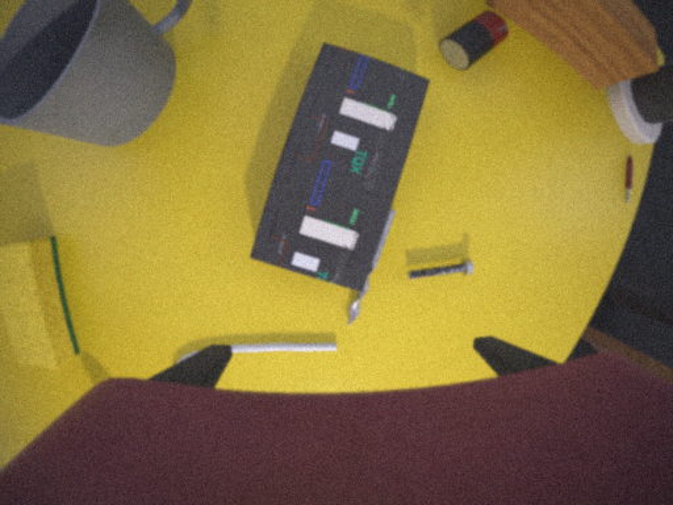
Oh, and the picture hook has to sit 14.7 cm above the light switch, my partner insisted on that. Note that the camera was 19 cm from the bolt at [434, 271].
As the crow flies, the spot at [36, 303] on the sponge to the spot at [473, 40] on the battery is 34.9 cm.
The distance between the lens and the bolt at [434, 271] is 19 cm.
